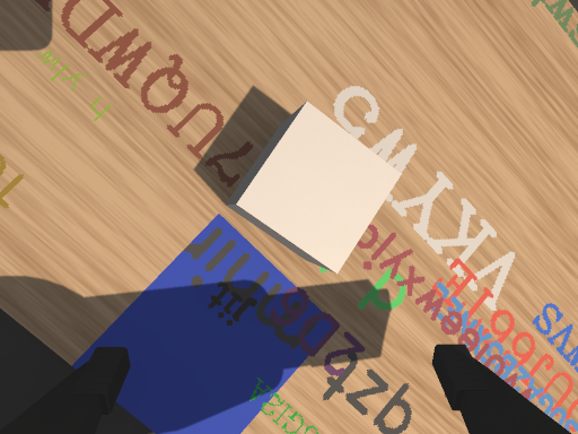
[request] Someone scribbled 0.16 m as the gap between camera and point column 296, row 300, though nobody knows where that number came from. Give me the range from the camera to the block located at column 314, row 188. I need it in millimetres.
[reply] I'd estimate 116 mm.
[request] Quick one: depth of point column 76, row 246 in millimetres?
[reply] The camera is 134 mm from point column 76, row 246.
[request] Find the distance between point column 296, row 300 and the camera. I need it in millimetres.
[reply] The camera is 149 mm from point column 296, row 300.
